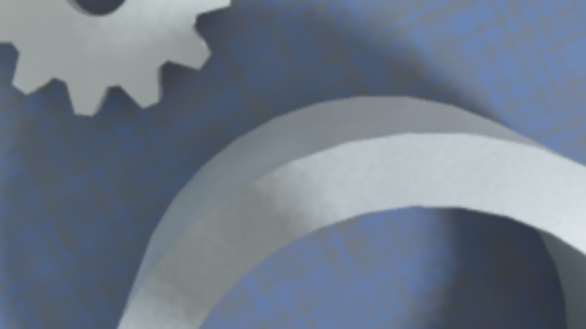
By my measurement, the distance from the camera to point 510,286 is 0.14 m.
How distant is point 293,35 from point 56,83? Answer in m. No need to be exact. 0.03 m
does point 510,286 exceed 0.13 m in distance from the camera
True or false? true
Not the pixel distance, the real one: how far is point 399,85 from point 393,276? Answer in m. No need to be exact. 0.03 m
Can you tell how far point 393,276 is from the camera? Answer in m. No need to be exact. 0.14 m
